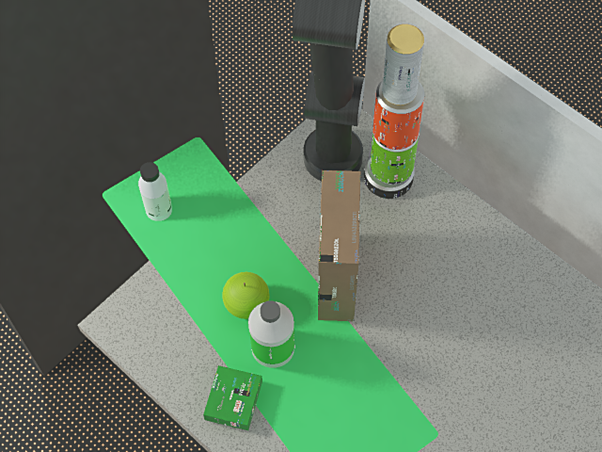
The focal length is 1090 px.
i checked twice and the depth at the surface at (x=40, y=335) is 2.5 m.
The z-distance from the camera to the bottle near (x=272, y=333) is 1.64 m.
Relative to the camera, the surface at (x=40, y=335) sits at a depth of 2.5 m.
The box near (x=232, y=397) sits 1.69 m from the camera.
